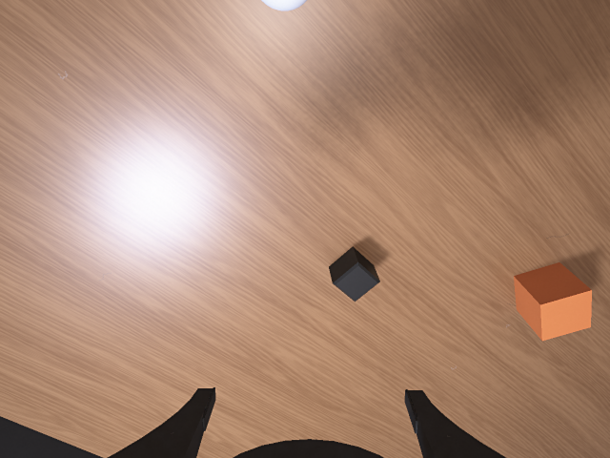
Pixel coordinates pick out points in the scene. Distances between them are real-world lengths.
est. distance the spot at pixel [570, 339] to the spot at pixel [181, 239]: 11.7 inches
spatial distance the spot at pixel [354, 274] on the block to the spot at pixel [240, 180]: 3.4 inches
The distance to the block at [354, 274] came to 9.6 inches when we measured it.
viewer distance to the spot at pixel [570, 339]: 12.3 inches
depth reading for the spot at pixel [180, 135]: 8.6 inches
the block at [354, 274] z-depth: 9.6 inches
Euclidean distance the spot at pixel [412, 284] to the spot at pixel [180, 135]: 6.9 inches
